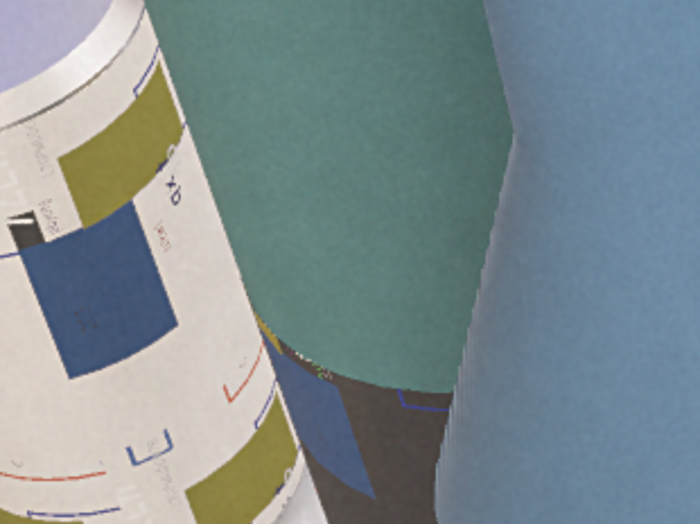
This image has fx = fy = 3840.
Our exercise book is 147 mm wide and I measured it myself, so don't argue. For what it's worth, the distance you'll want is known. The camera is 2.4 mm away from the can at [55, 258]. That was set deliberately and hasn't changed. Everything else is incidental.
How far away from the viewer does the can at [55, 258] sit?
2.4 mm can't be right. It looks like about 694 mm.
